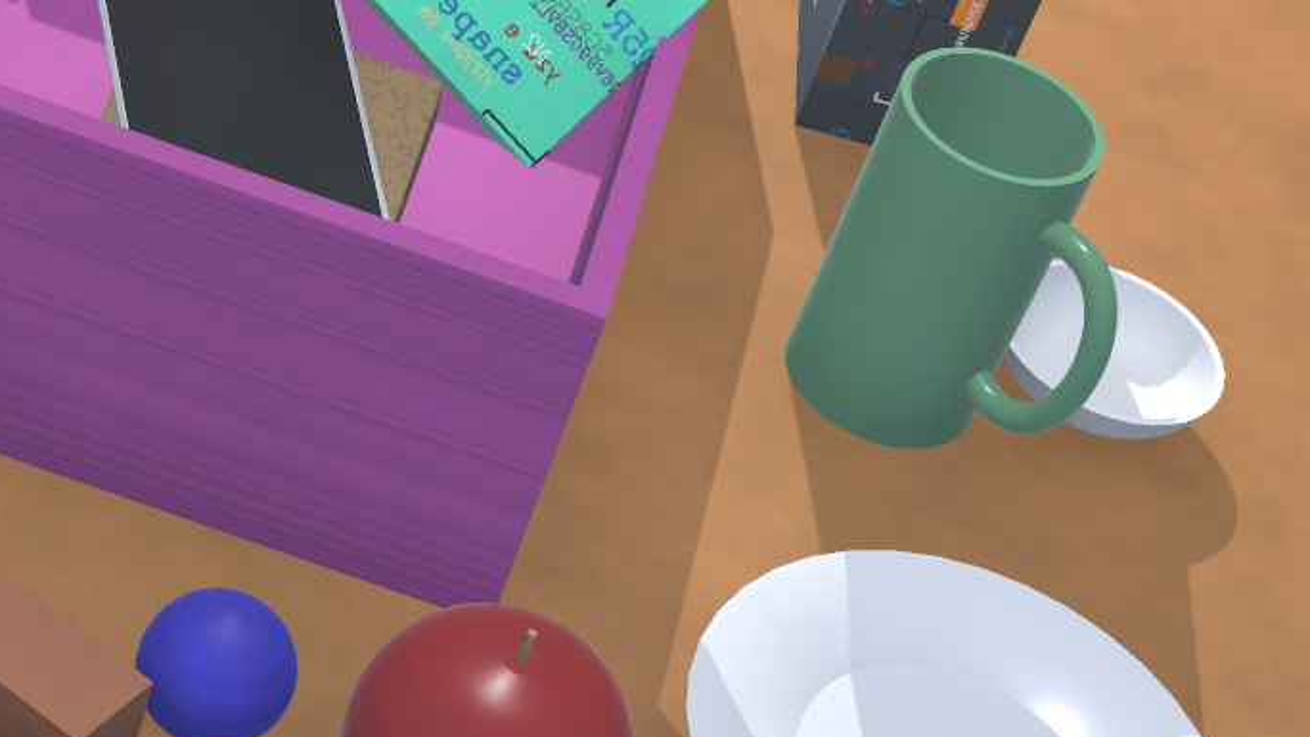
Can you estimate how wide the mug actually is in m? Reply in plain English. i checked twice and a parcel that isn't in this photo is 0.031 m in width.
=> The mug: about 0.092 m.
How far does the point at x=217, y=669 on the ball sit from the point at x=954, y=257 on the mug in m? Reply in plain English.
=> Somewhere around 0.276 m.
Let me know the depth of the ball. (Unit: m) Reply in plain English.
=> Roughly 0.808 m from the viewpoint.
